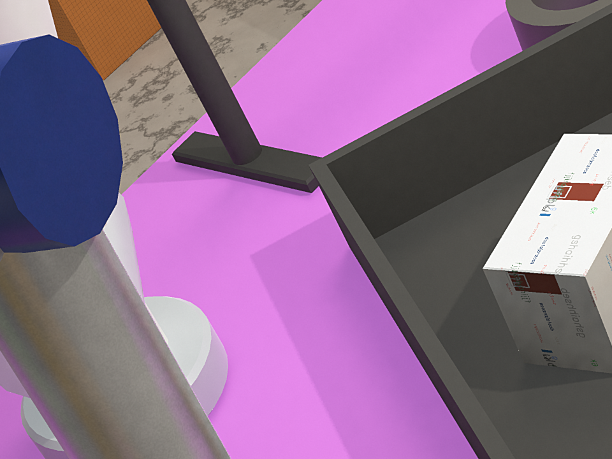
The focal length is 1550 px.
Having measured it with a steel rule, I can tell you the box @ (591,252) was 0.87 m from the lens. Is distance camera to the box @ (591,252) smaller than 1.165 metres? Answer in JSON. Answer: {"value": true}
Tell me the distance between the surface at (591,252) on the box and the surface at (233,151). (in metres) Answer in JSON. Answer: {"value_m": 0.419}
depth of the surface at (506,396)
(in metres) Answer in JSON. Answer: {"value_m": 0.926}
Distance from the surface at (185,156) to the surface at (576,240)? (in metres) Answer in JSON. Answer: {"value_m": 0.472}
